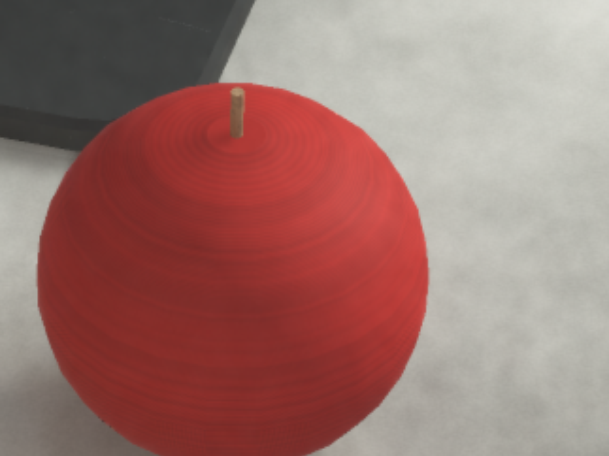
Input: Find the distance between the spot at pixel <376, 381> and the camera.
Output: Around 461 mm.
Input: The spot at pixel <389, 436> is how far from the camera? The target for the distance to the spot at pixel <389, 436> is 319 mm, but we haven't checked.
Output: Around 497 mm.
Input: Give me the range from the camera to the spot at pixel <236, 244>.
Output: Around 441 mm.
